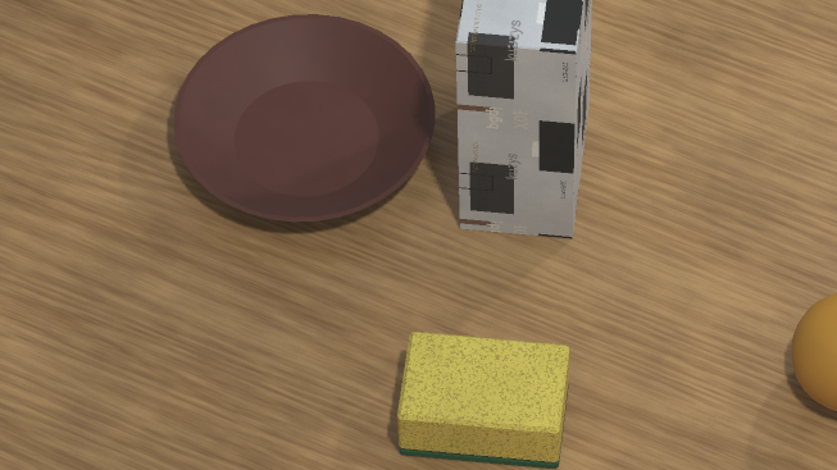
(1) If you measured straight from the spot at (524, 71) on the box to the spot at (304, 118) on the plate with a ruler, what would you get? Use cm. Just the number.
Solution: 21
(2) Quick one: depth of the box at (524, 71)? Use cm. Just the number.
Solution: 183
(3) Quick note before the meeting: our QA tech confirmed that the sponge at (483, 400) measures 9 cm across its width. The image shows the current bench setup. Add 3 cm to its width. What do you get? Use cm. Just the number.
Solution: 12
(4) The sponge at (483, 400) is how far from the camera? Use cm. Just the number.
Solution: 193
